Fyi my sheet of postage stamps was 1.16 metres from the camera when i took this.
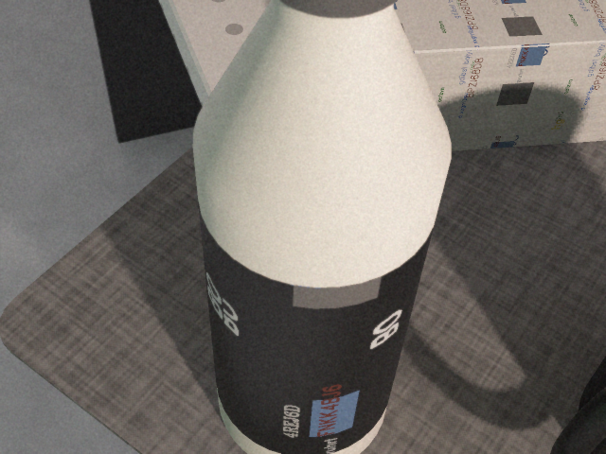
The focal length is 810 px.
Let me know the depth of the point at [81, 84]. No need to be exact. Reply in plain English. 1.31 metres or so.
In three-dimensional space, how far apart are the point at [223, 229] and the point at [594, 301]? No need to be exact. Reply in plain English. Around 0.21 metres, point to point.
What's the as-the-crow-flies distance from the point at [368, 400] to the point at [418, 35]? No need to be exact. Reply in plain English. Just about 0.17 metres.
